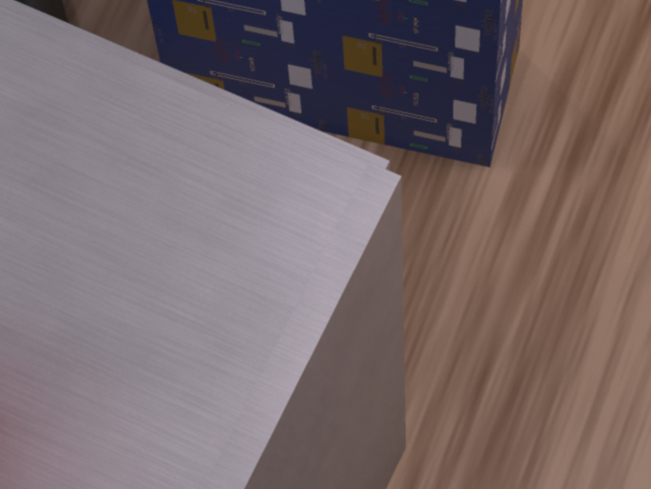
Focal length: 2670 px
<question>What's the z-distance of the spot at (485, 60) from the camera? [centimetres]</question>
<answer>109.8 centimeters.</answer>
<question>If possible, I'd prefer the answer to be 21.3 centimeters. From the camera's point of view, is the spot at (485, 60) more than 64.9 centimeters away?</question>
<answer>Yes.</answer>
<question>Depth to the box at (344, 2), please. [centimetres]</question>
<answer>108 centimeters.</answer>
